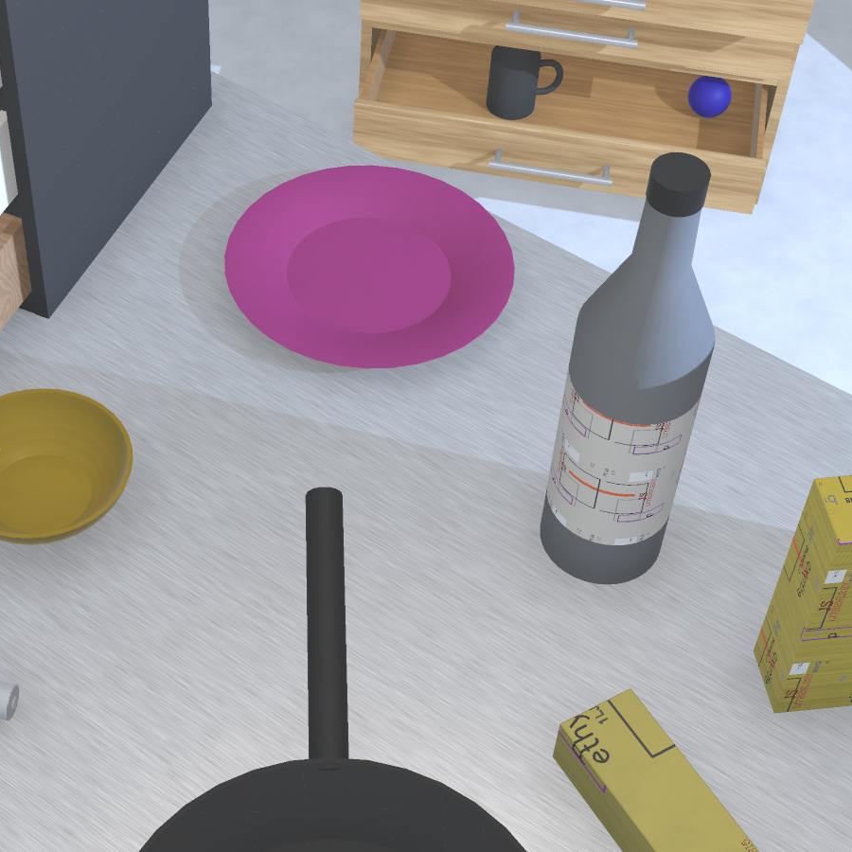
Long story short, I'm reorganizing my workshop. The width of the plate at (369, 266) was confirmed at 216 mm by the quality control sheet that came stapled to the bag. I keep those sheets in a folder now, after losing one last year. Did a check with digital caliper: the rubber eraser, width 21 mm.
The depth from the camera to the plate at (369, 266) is 1378 mm.
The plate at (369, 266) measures 216 mm across.
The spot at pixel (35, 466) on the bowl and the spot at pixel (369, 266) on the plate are 305 mm apart.
